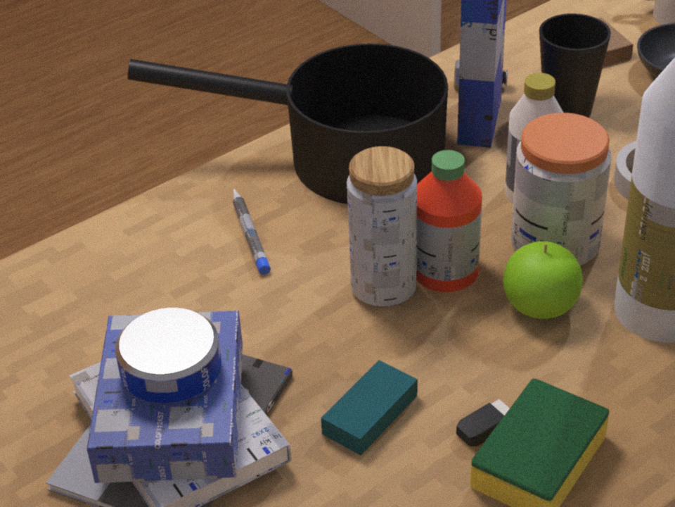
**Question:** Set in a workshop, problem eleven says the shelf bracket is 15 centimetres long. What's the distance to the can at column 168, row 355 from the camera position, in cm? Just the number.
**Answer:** 106

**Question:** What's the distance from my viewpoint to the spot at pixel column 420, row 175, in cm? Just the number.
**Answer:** 138

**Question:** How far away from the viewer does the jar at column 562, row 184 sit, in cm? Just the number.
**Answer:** 122

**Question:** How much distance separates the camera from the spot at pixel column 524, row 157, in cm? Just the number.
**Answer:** 124

